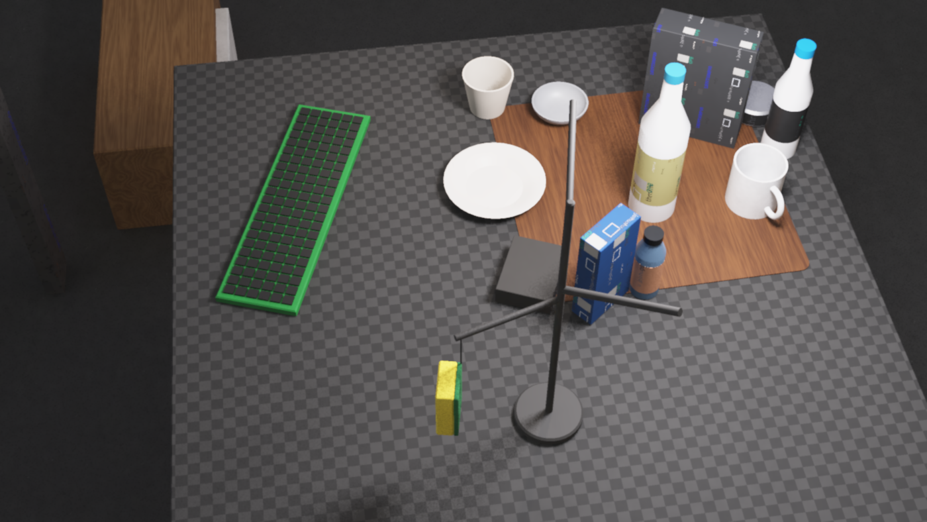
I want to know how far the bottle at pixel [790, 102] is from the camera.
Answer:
2.09 metres
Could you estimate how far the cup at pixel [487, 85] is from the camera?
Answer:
2.27 metres
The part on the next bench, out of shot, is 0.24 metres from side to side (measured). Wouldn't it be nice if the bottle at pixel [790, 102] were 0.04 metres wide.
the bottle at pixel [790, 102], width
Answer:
0.06 metres
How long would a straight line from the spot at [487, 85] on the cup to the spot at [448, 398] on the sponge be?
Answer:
0.81 metres
